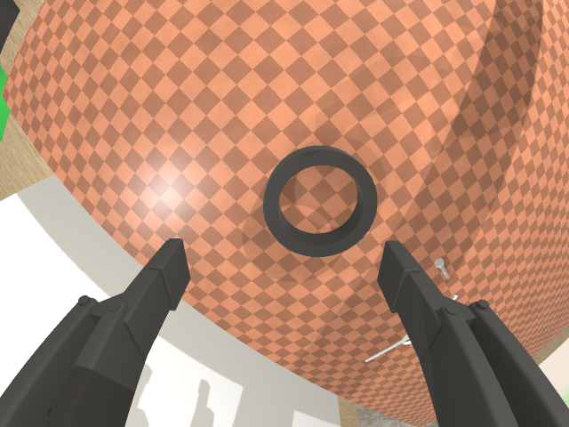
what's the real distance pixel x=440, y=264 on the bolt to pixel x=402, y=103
7.3 inches.

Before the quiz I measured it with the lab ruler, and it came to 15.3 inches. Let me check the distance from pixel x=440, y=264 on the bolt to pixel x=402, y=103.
15.3 inches.

